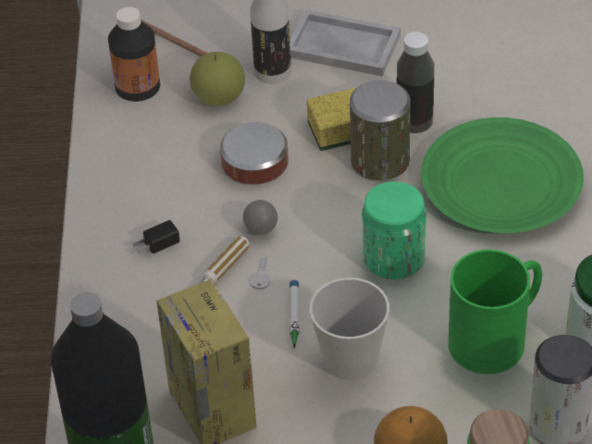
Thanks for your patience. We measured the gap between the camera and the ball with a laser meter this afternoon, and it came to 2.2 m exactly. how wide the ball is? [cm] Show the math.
Depth ≈ 220.0 cm (as stated)
Edge pixels: (242, 217), (277, 217)
Size in the image = 277 - 242 = 35 px
Focal length ≈ 1850 px
Actual size = depth × size in the image / focal length = 220.0 × 35 / 1850 = 4.2 cm
